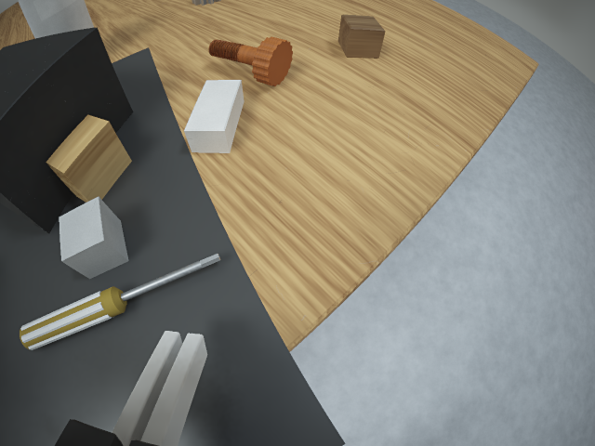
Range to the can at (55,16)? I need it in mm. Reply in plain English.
It's roughly 171 mm from the lens.
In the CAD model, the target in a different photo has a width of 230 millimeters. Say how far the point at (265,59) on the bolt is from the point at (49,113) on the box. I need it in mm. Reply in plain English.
Approximately 150 mm.
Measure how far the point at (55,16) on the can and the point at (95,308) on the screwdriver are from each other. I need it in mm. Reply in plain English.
Approximately 282 mm.
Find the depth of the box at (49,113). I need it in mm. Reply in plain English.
Roughly 128 mm.
